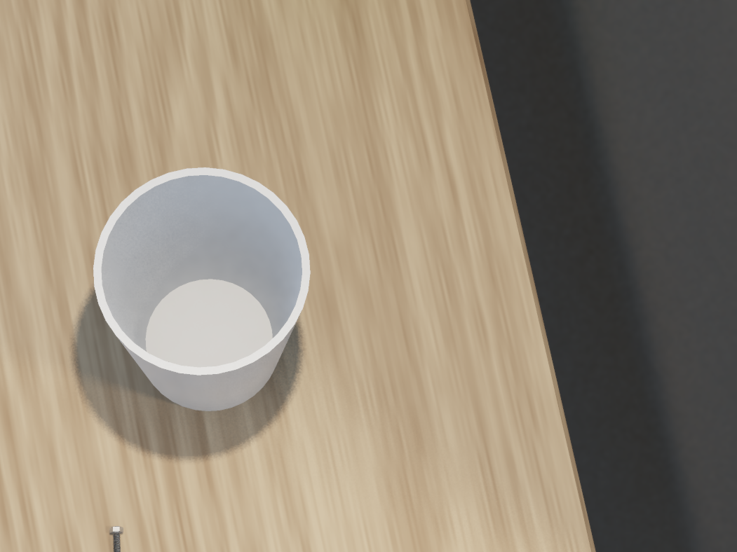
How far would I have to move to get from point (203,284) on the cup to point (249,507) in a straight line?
0.09m.
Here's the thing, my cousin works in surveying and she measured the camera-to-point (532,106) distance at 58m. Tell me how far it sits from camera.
That 58m doesn't fit this picture. I'd estimate 1.69m.
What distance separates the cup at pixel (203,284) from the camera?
1.46m.
